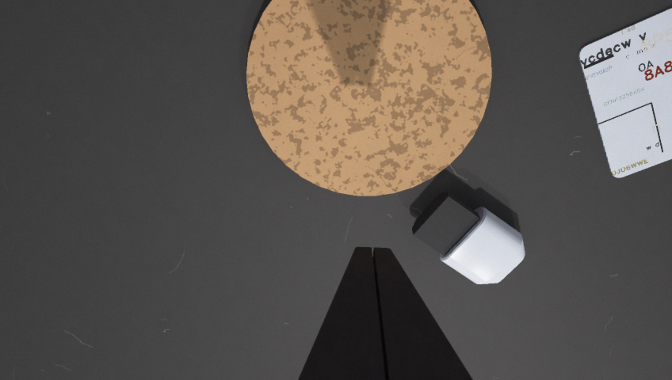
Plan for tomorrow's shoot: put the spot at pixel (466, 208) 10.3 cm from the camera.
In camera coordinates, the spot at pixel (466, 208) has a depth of 18.1 cm.
